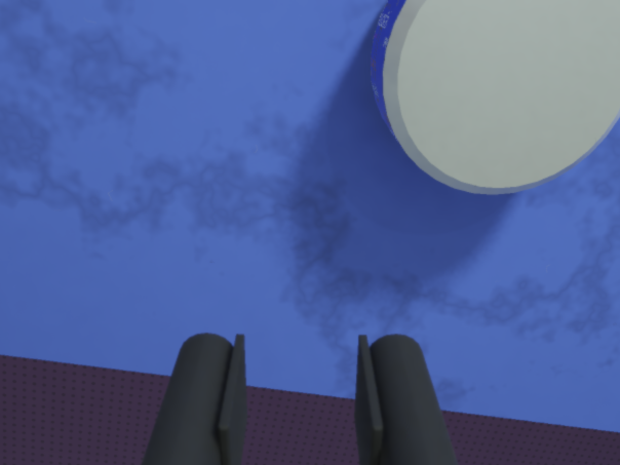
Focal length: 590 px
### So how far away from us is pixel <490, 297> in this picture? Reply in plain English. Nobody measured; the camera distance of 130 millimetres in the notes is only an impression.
265 millimetres.

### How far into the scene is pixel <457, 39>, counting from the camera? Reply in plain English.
About 183 millimetres from the camera.

